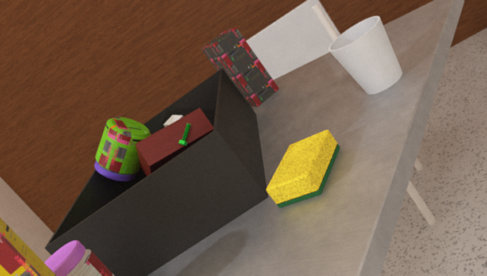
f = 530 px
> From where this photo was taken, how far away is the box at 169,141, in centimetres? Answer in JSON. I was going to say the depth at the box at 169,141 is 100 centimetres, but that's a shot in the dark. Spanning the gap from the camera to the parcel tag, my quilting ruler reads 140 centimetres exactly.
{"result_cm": 92.8}
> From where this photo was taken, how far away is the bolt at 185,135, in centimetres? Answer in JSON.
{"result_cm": 92.1}
